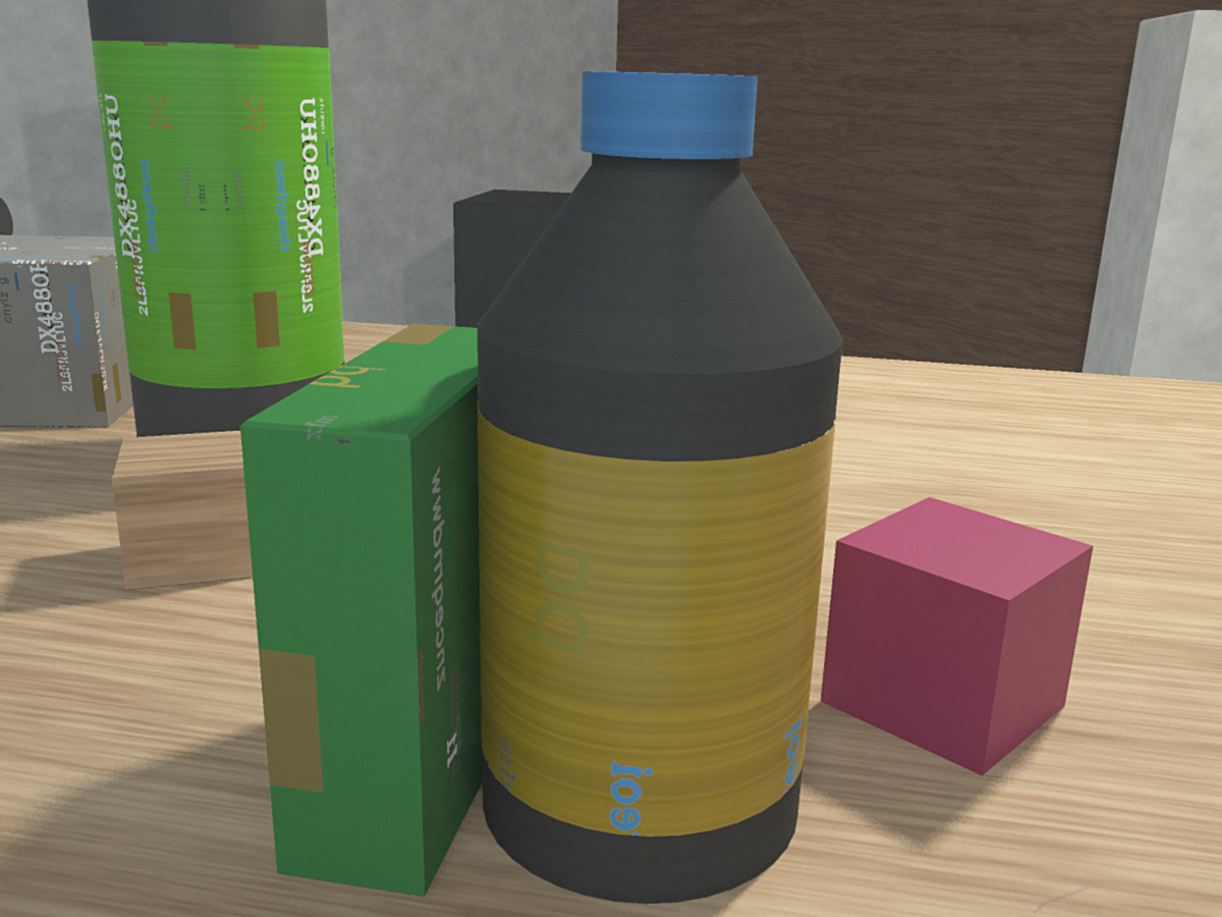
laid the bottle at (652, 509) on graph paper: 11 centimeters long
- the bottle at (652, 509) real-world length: 11 centimeters
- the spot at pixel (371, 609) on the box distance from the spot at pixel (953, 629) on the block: 10 centimeters
